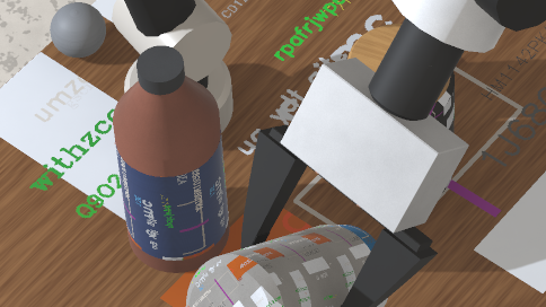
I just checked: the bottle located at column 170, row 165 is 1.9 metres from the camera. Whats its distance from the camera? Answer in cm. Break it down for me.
Distance = 190.0 cm (as stated)
So the depth is 190.0 cm.
